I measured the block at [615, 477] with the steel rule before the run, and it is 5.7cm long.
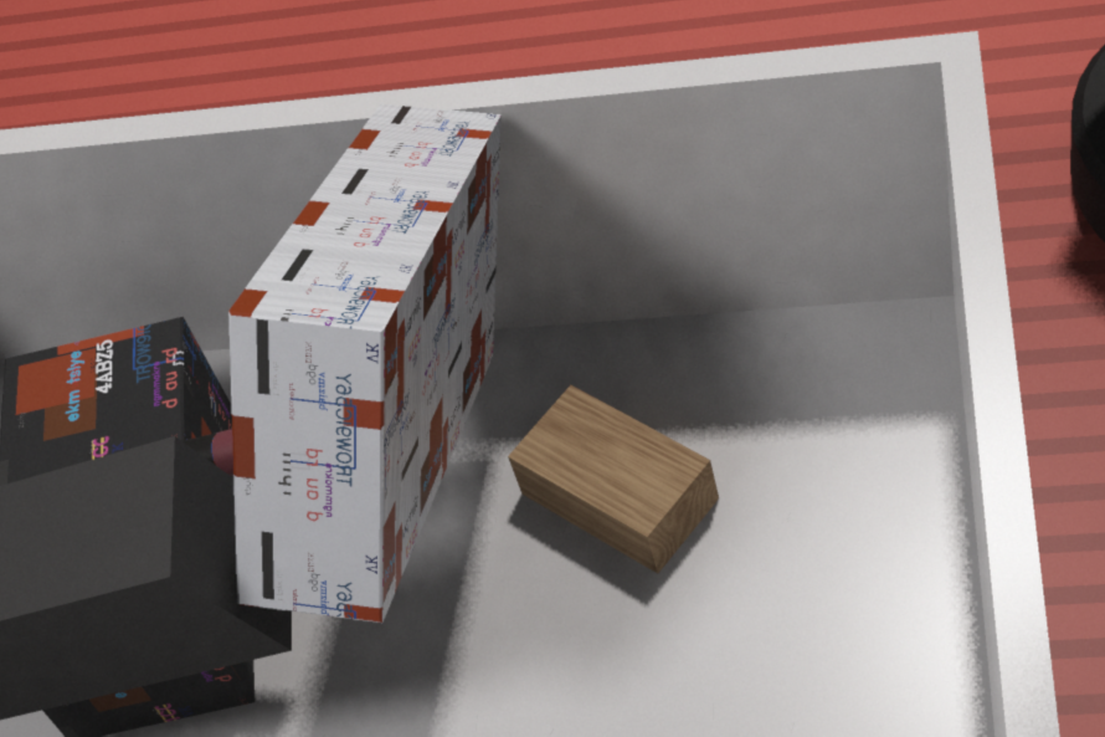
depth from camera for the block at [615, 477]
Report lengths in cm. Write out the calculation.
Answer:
Real size = 5.7 cm, as given
Opposite edges: (533, 428), (697, 524)
Size in the image = sqrt((697 - 533)**2 + (524 - 428)**2) = 190 px
Focal length ~ 1890 px
Distance from the camera = focal length * real size / size in the image = 1890 * 5.7 / 190 = 56.7 cm
